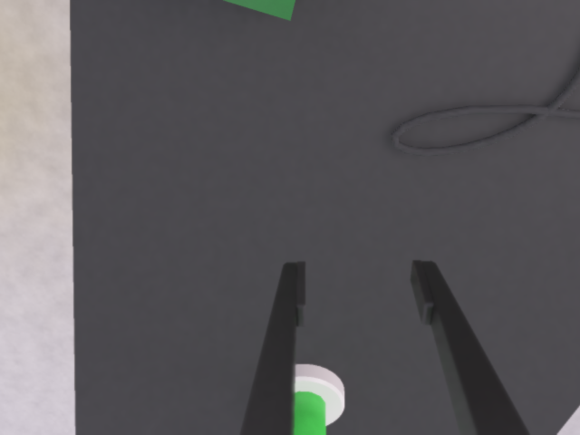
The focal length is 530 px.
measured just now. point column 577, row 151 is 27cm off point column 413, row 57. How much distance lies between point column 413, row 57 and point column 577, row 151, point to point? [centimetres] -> 27
